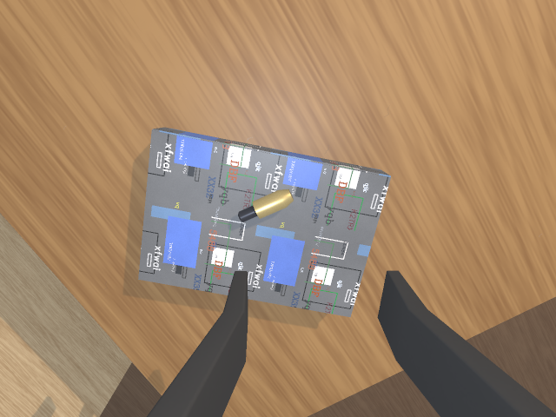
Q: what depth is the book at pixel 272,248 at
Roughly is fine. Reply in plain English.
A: 27 cm or so.
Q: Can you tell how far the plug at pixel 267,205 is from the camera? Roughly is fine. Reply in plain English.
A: Approximately 25 cm.
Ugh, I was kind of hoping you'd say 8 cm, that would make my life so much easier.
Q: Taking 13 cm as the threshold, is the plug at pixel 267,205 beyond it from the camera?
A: Yes.
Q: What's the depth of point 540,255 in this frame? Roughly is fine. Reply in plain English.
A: I'd say 30 cm.
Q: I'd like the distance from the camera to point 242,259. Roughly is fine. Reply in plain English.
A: It's roughly 27 cm from the lens.
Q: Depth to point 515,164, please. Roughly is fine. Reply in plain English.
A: It's 28 cm away.
